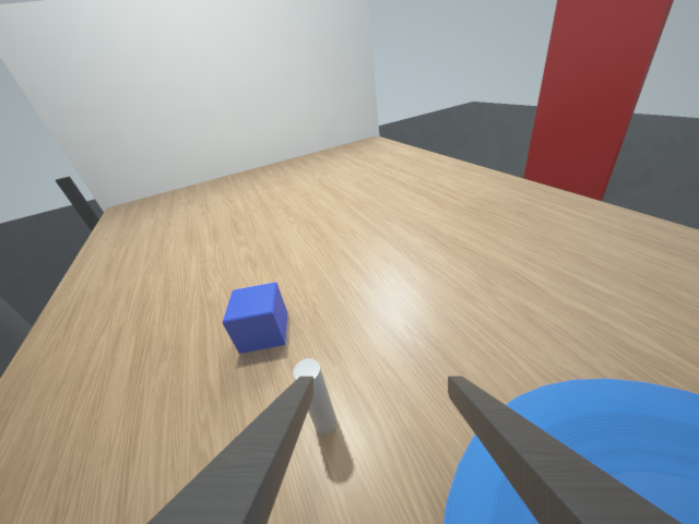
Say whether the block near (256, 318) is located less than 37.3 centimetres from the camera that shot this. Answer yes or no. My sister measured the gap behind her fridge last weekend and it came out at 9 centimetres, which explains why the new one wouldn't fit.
Yes
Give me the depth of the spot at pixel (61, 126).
Roughly 65.2 centimetres
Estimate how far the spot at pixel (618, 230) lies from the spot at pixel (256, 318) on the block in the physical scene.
Roughly 44.5 centimetres
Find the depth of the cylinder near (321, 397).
Roughly 20.4 centimetres
